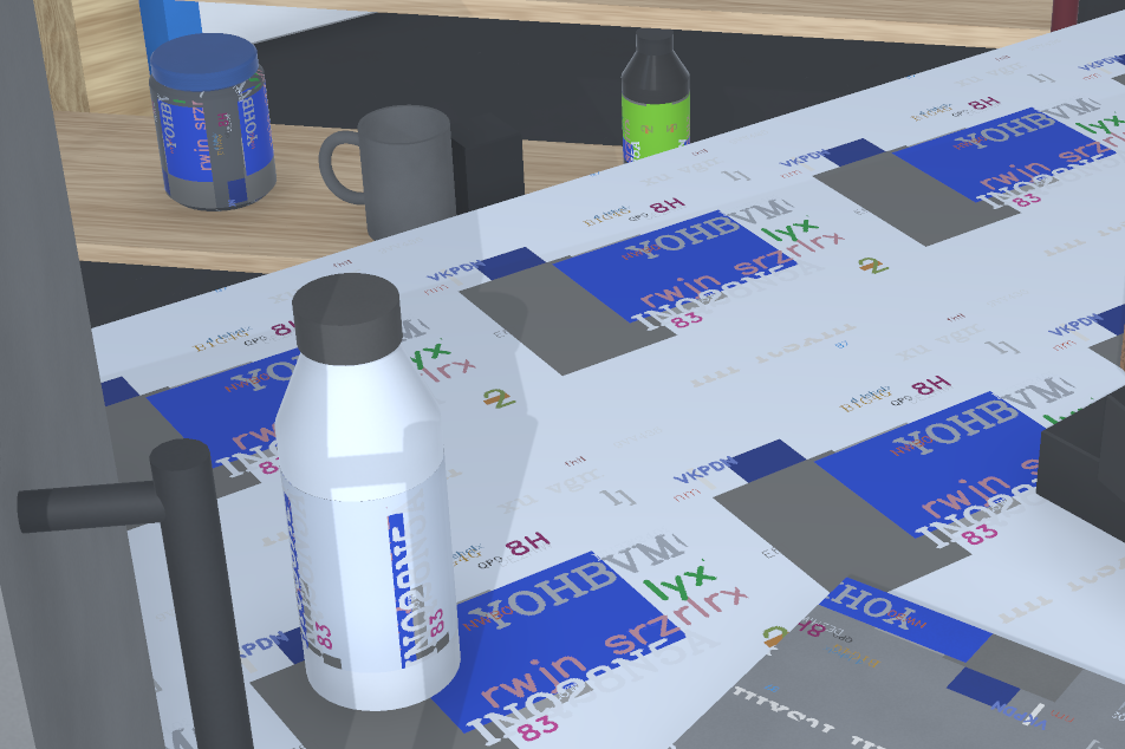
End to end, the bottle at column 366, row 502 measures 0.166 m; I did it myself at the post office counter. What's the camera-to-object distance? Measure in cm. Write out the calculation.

Actual span = 16.6 cm (your figure)
Edges: (343, 273), (386, 709)
Span in pixels = sqrt((386 - 343)^2 + (709 - 273)^2) = 438 px
Focal length: about 2350 px
Depth = focal length * actual span / span in pixels = 2350 * 16.6 / 438 = 89.1 cm
